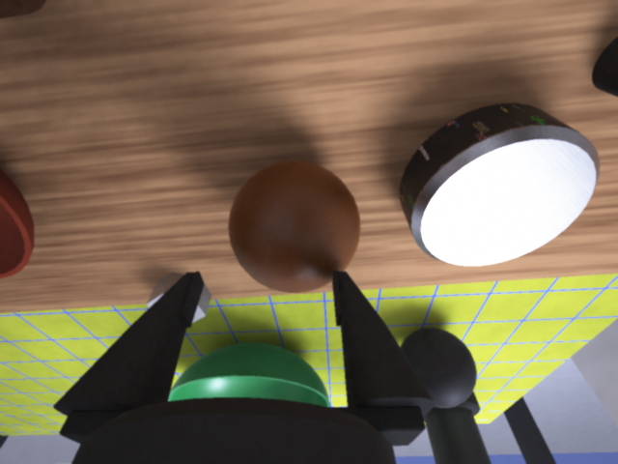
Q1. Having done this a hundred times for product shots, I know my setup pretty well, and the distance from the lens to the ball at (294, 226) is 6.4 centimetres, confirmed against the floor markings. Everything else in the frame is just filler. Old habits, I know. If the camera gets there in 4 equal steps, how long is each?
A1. 1.6 centimetres

